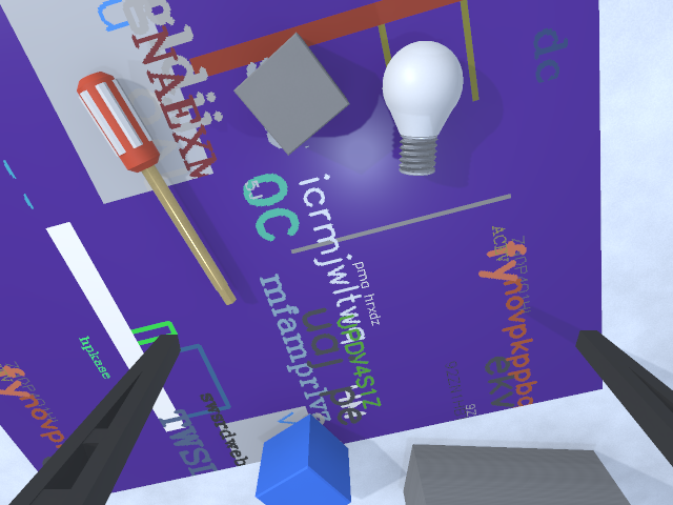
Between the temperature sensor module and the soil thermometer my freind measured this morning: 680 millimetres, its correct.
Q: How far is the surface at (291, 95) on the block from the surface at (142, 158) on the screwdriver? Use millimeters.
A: 77
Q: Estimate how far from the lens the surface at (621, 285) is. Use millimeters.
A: 243
